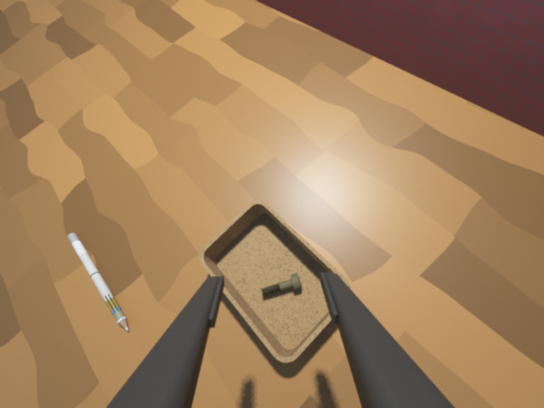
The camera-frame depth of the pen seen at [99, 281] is 10.6 inches.
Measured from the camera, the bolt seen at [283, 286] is 9 inches away.
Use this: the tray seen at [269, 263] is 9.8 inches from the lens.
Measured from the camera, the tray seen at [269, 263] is 9.8 inches away.
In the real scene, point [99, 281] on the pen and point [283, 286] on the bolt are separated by 8.2 inches, point to point.
